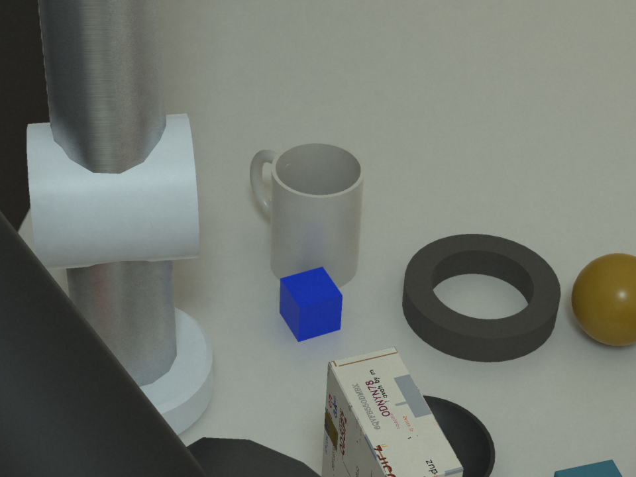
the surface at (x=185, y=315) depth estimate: 94.6 centimetres
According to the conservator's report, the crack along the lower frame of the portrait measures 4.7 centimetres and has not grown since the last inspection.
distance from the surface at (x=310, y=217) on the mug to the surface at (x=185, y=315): 11.5 centimetres
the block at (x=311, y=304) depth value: 96 centimetres
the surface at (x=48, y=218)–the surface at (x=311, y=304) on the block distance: 24.3 centimetres
